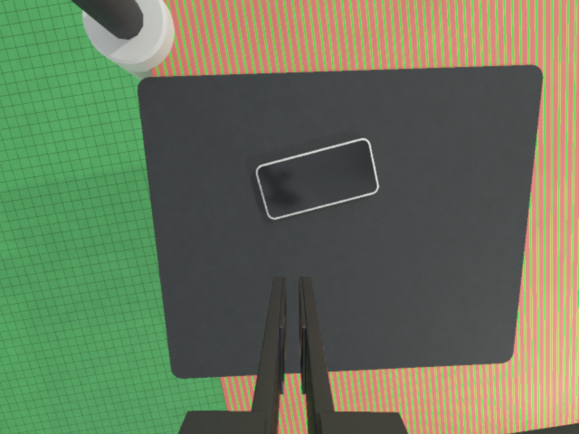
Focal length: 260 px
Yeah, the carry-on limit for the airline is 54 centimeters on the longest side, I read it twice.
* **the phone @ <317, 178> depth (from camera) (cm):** 31.6
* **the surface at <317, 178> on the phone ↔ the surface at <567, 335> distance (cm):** 42.5
